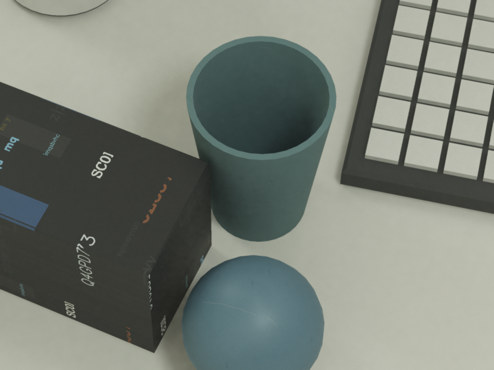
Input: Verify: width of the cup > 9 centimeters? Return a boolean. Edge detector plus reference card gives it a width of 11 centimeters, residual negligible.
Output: true
